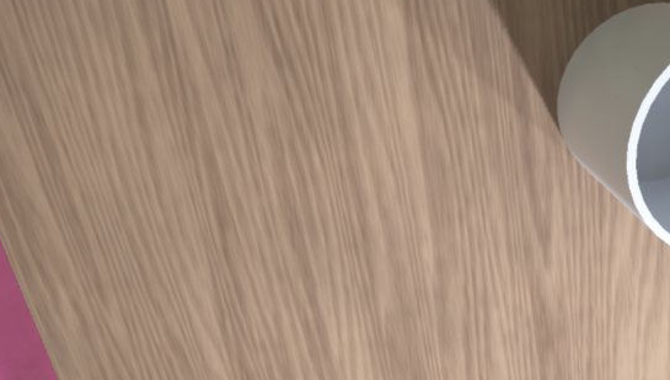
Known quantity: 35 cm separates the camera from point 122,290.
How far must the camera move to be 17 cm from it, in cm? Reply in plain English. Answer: That would be 18 cm.
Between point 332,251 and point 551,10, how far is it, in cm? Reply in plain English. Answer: 16.5 cm
